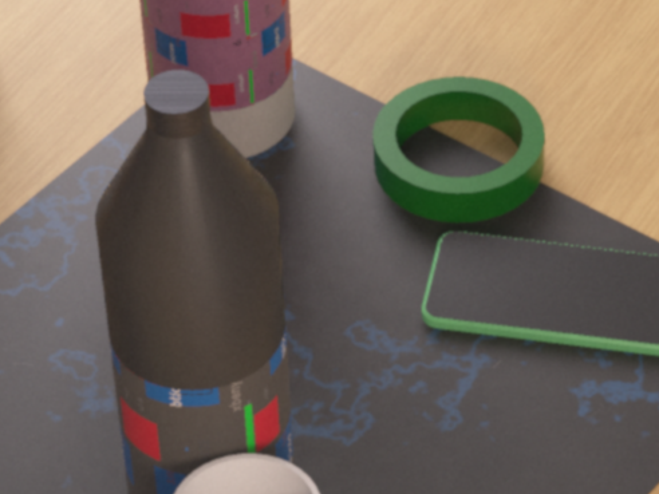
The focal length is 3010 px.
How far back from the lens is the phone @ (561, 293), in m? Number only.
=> 1.72
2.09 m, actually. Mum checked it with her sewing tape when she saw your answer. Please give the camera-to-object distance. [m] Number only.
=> 2.09
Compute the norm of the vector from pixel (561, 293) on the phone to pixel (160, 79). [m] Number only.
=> 0.48
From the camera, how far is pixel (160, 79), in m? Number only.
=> 1.71
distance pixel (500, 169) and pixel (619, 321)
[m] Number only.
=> 0.16
